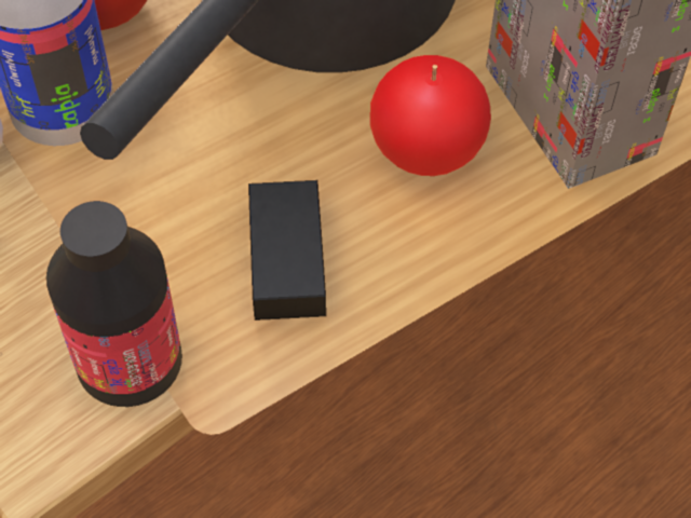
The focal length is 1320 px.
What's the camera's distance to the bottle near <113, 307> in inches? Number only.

23.9

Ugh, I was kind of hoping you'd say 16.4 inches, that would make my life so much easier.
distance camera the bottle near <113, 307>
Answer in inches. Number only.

23.9

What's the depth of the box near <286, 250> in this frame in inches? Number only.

27.8

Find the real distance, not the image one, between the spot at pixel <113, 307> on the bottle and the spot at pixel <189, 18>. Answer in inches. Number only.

6.6

